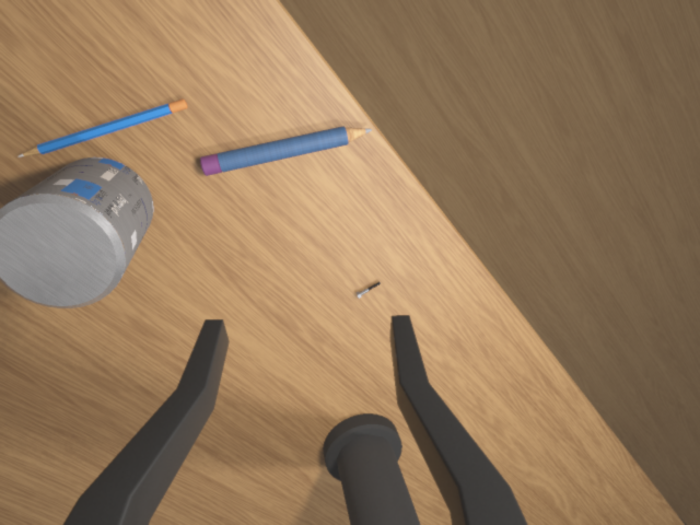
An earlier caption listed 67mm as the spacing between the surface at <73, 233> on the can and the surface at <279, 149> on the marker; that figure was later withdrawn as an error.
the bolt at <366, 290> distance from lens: 446mm.
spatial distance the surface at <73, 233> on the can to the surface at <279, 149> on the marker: 160mm.
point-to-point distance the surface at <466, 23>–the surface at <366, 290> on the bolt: 1001mm.
